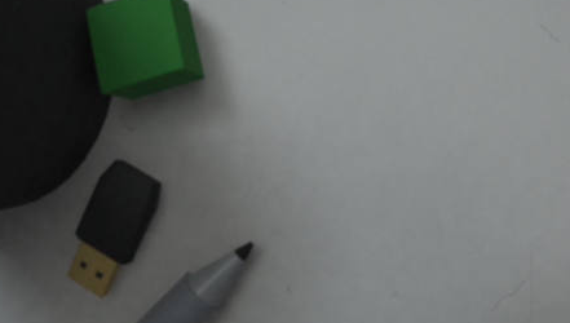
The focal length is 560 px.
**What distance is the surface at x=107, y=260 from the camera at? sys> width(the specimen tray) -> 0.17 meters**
0.145 meters.

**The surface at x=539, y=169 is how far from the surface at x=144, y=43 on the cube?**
0.106 meters.

